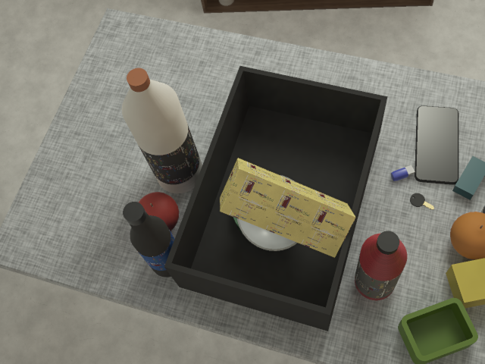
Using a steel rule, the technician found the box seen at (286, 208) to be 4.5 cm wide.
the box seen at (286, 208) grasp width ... 4.5 cm
